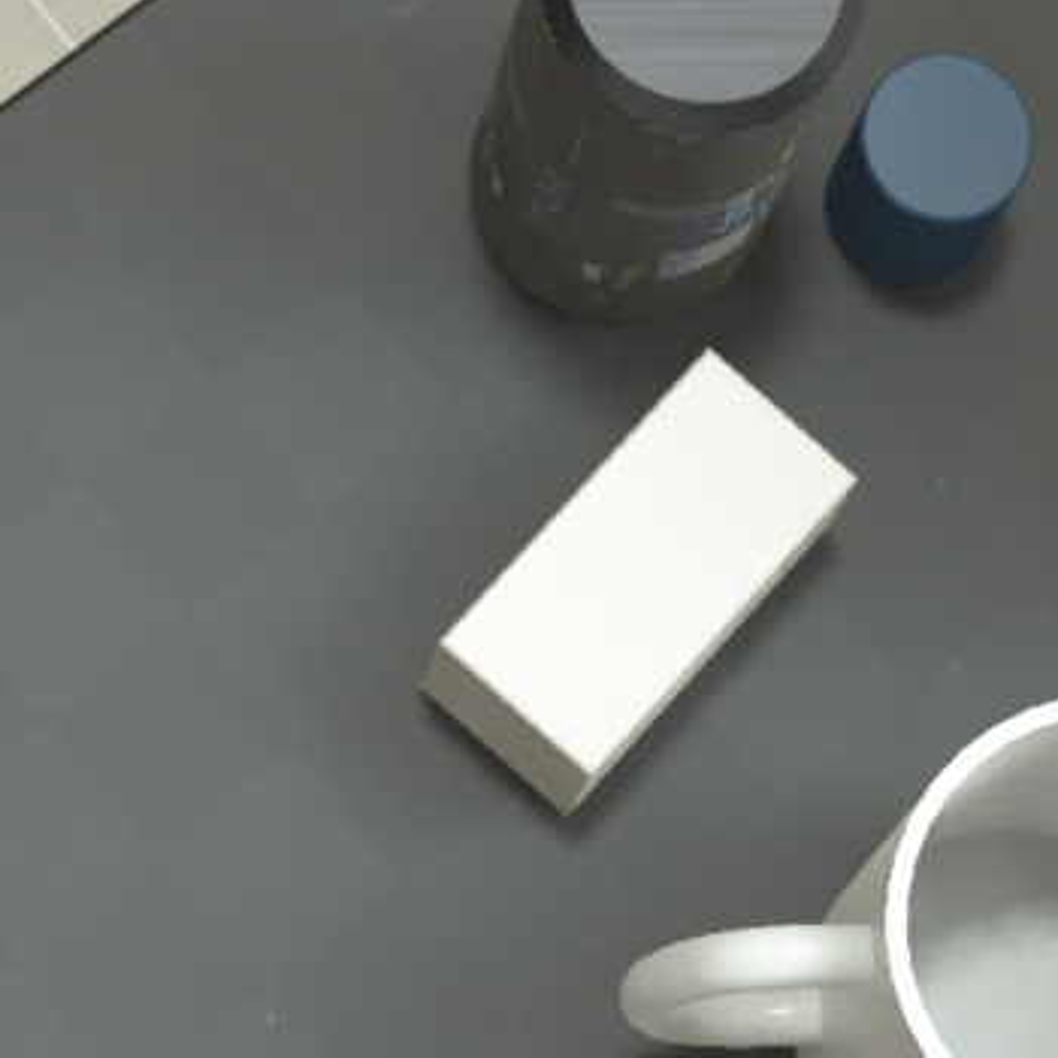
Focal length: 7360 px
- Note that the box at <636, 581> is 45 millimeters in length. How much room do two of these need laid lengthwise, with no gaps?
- 90 millimeters.
